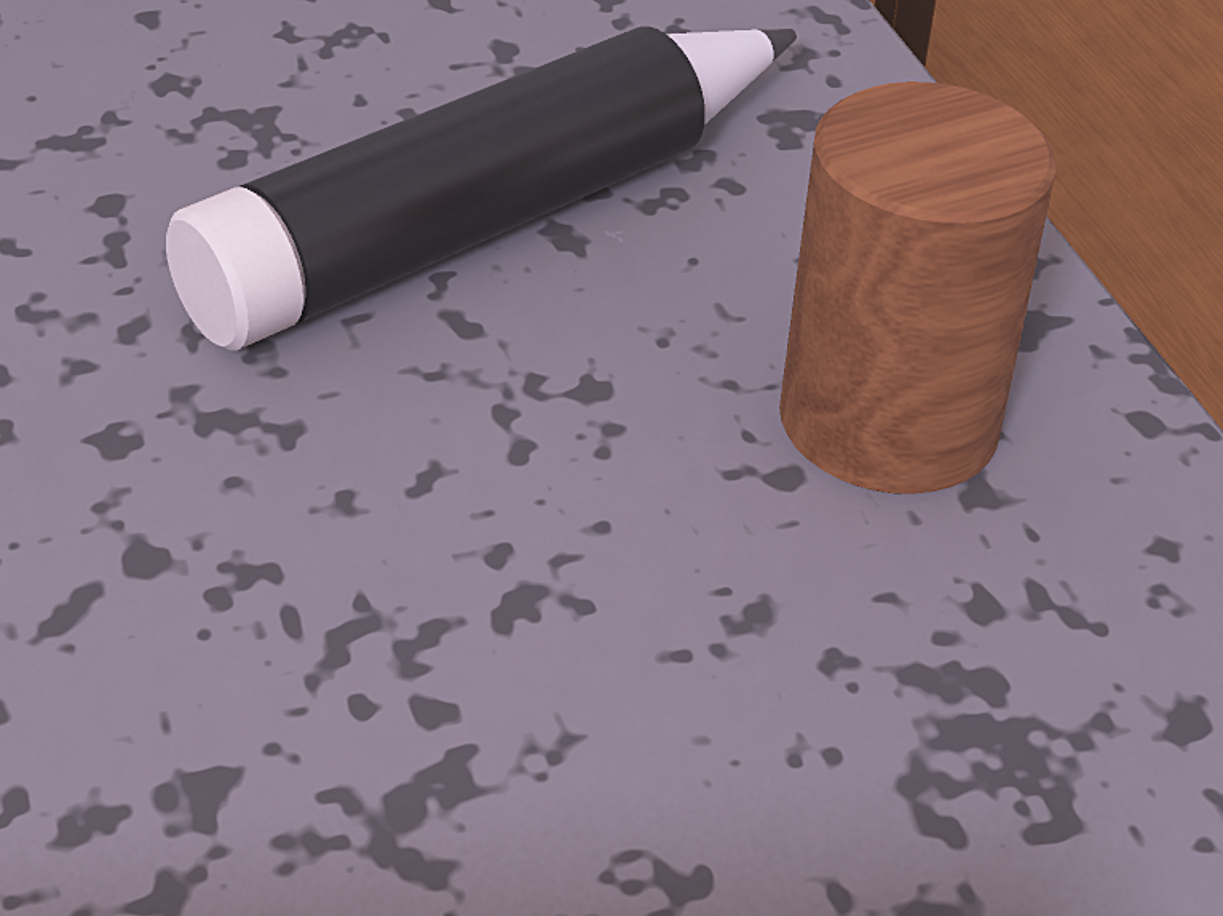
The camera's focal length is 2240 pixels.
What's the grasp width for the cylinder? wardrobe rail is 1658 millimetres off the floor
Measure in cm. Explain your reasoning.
Distance ≈ 24.7 cm
Opposite edges: (796, 272), (1028, 302)
Size in pixels = sqrt((1028 - 796)^2 + (302 - 272)^2) = 234 px
Real size = distance * size in pixels / focal length = 24.7 * 234 / 2240 = 2.6 cm
